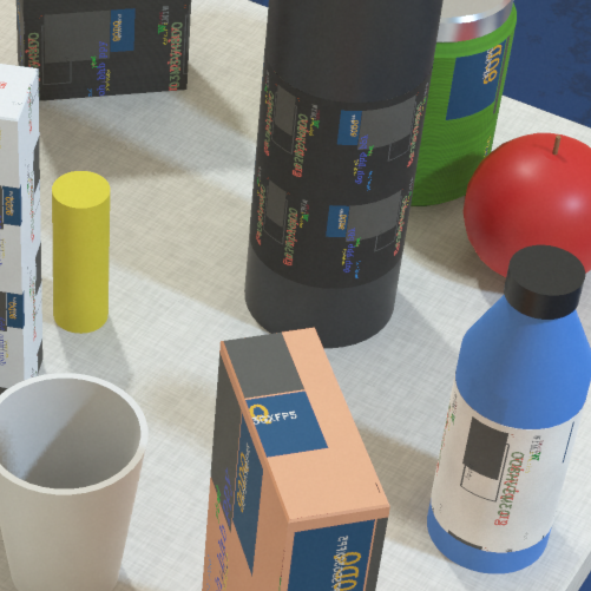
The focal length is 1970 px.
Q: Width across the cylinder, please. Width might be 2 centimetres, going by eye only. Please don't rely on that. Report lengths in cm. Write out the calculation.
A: Depth ≈ 94.7 cm
Edge pixels: (53, 252), (109, 252)
Span in pixels = 109 - 53 = 56 px
True span = depth * span in pixels / focal length = 94.7 * 56 / 1970 = 2.7 cm
